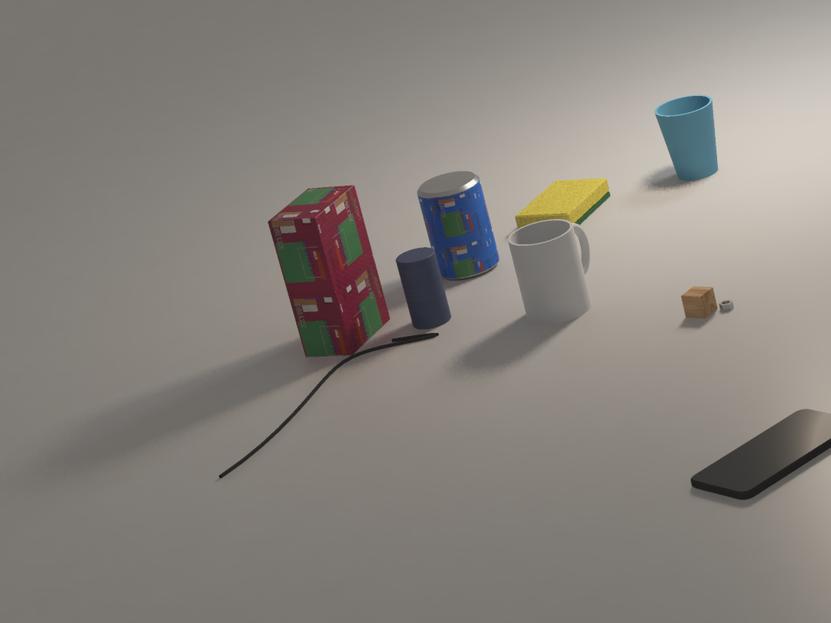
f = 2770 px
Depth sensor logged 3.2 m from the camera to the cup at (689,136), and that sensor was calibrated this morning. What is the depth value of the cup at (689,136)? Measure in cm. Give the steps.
Depth = 320.0 cm (given)
There's nothing to calculate: the depth is 320.0 cm.
